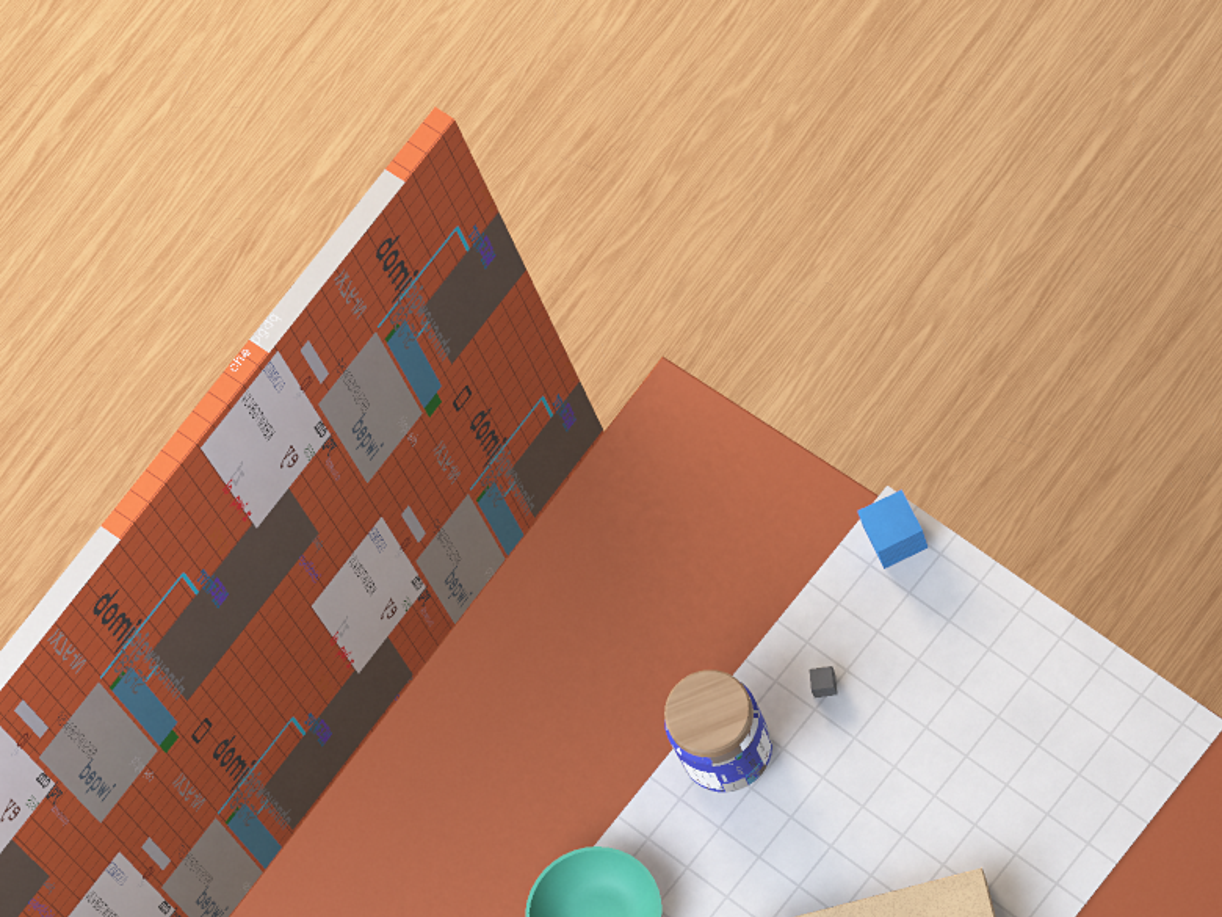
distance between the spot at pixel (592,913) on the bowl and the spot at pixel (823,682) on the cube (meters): 0.26
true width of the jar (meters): 0.07
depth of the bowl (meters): 3.68
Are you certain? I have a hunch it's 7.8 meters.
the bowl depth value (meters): 3.68
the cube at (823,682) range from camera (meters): 3.7
